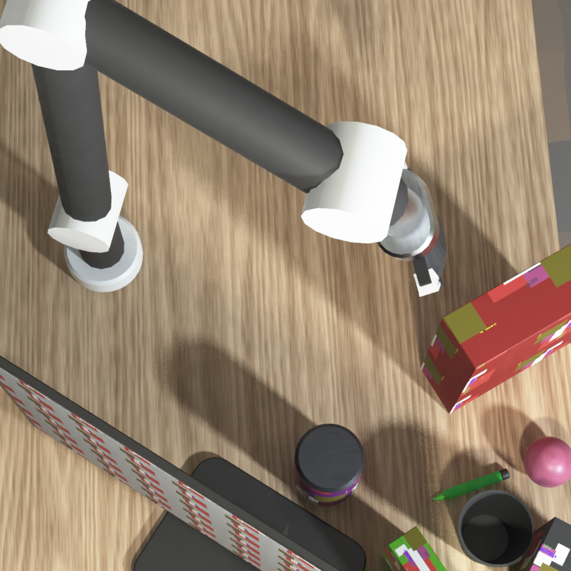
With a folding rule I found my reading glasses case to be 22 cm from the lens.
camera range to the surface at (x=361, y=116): 175 cm
